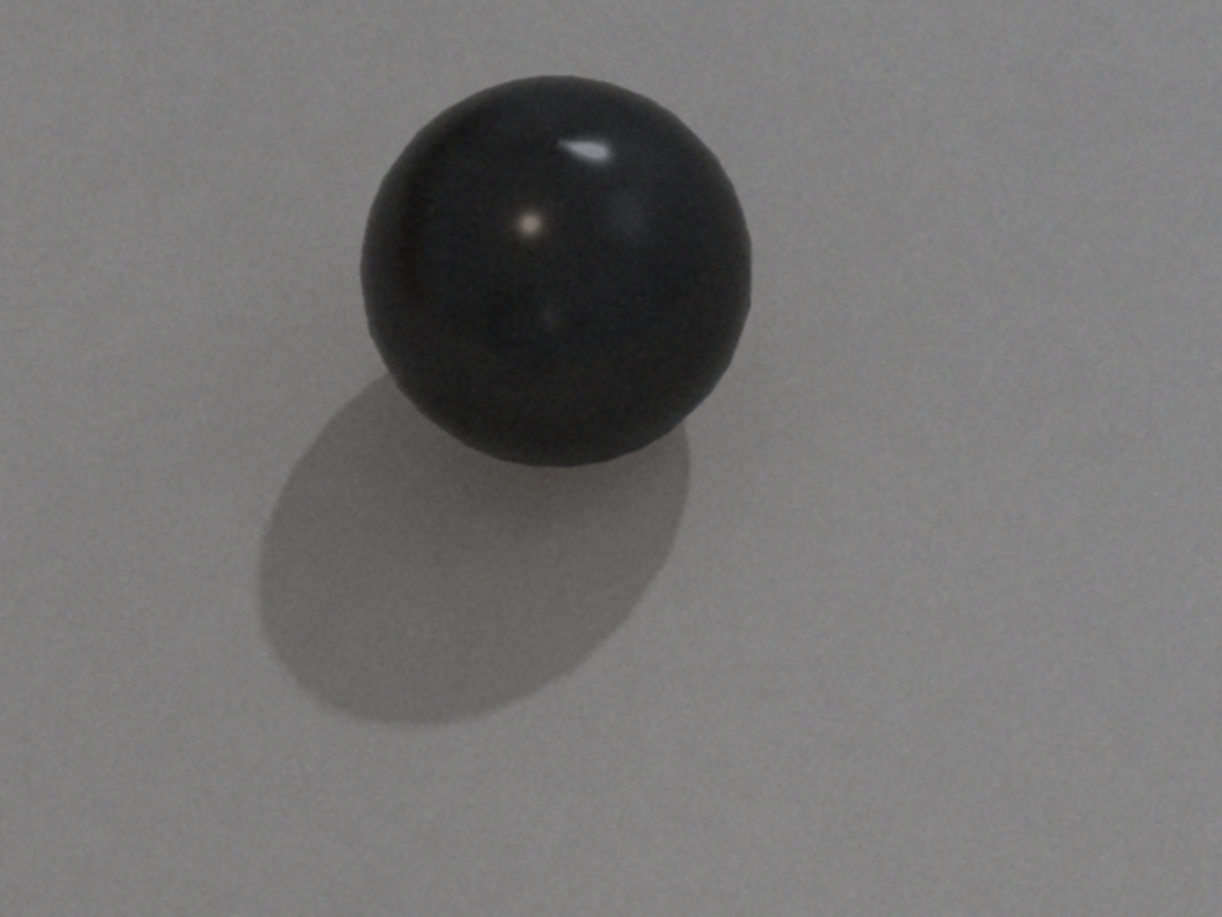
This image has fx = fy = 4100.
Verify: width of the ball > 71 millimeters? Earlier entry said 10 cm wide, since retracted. no
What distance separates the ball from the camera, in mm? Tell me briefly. Around 397 millimeters.
